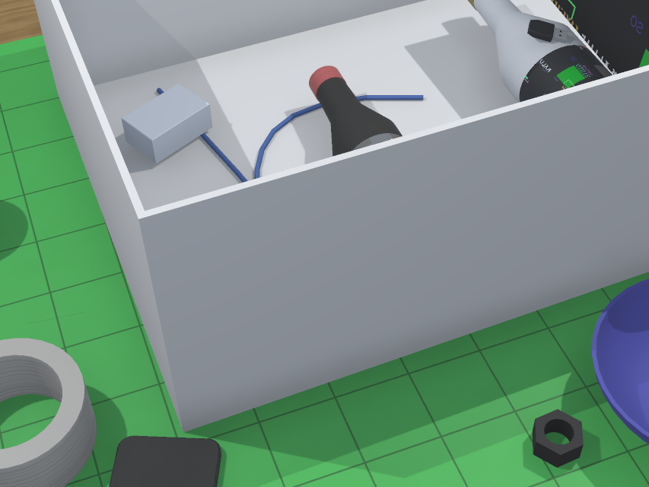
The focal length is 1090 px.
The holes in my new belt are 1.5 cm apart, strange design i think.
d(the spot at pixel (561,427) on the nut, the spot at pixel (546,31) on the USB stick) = 35.6 cm
